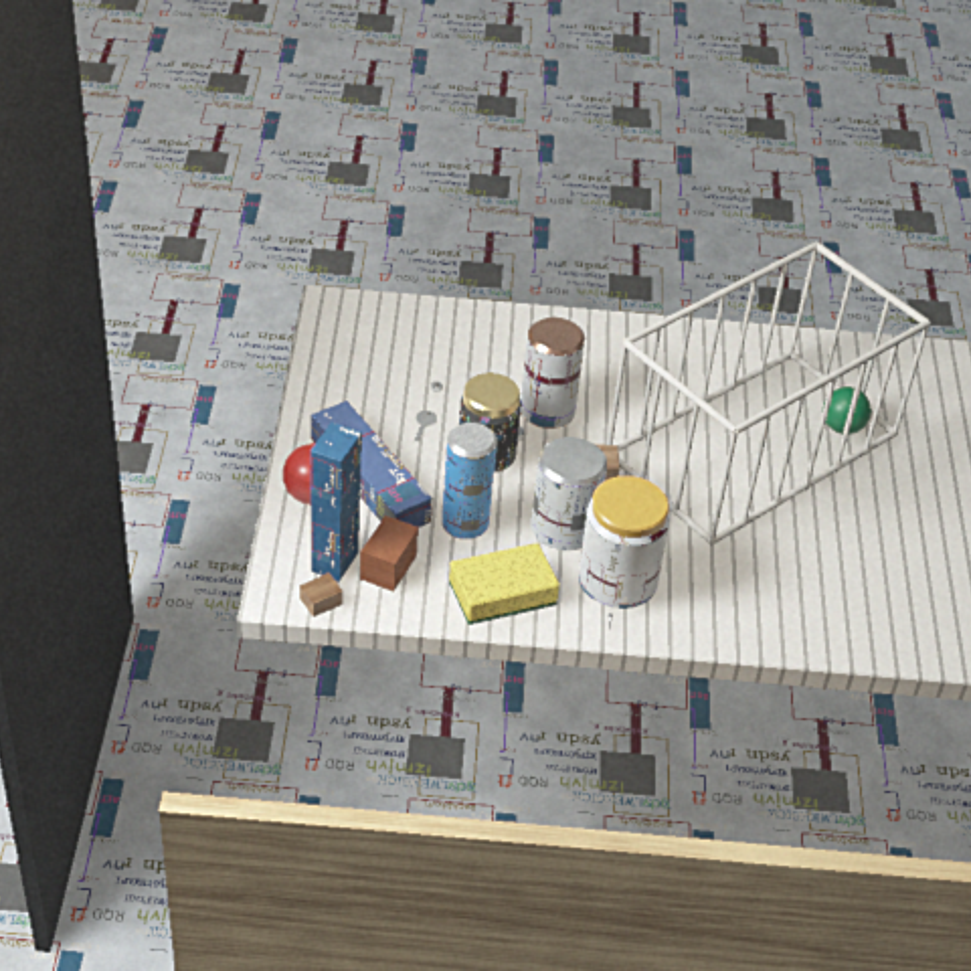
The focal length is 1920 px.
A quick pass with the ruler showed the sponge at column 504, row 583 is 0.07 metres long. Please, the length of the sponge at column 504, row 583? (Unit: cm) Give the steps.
Physical span = 7.0 cm (your figure)
So the length is 7.0 cm.
